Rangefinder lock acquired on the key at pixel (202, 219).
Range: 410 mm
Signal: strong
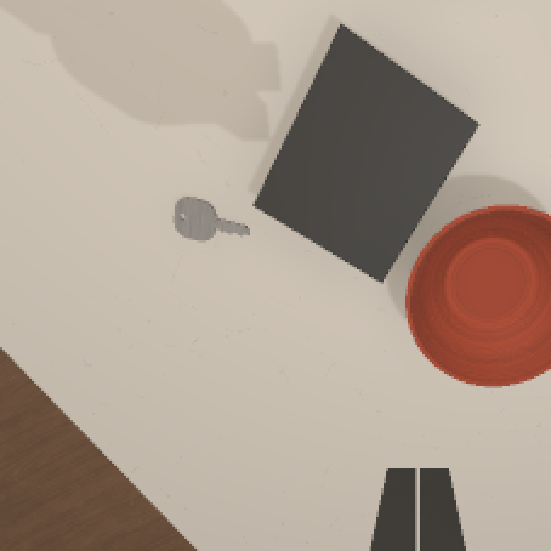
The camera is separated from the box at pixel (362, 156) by 356 mm.
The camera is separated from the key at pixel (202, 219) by 410 mm.
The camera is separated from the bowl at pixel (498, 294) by 378 mm.
